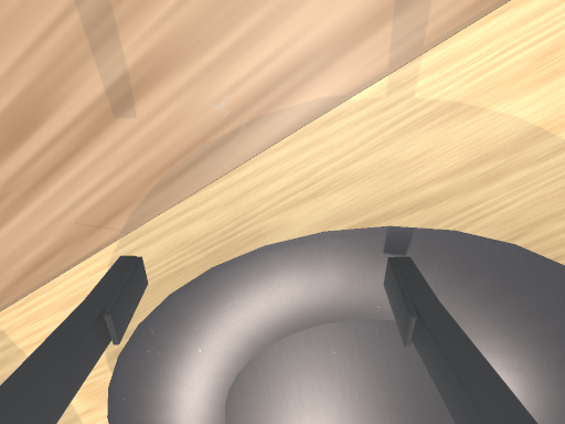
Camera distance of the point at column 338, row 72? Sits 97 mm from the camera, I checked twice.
97 mm

